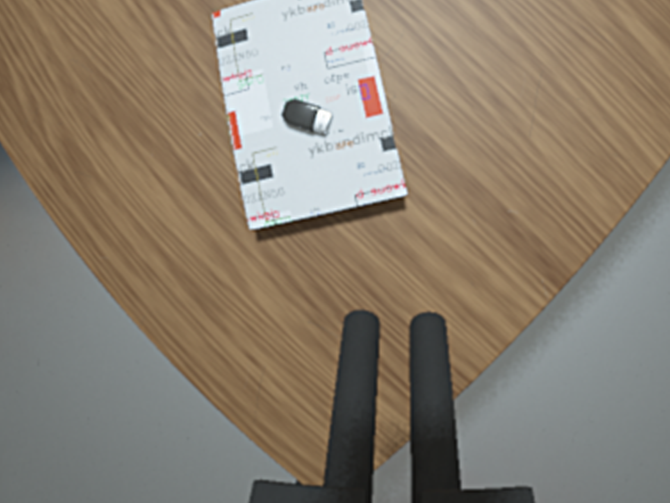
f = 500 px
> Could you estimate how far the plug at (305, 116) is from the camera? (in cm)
Roughly 36.9 cm.
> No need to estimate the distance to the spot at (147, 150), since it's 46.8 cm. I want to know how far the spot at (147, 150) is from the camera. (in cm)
46.8 cm.
